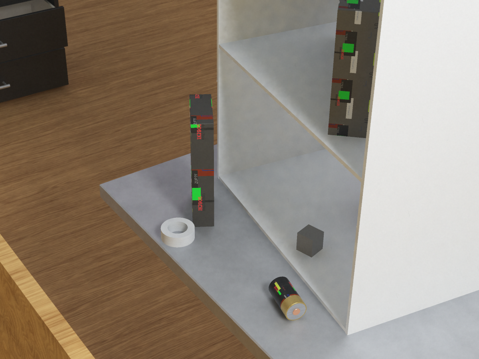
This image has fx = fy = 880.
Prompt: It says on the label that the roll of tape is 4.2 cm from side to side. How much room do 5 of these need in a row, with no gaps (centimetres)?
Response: Going by the figure you gave, it's 21 cm.

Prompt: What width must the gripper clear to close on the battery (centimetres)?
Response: 2.5 cm wide.

